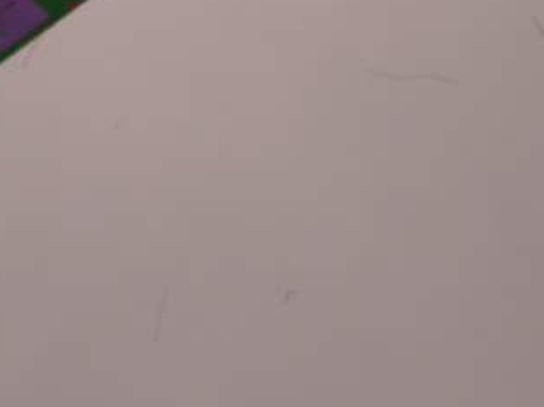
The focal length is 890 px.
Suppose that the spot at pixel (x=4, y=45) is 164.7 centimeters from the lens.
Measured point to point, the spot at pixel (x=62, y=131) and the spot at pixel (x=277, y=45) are 10 centimeters apart.
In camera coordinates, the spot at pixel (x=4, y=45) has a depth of 164.7 centimeters.
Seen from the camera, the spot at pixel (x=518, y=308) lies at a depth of 34.5 centimeters.
